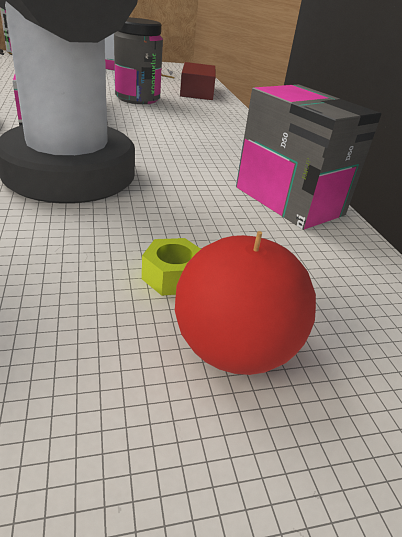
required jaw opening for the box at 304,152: 11.1 centimeters.
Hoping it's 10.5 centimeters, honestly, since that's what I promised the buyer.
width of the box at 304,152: 11.1 centimeters.
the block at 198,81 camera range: 67.7 centimeters.
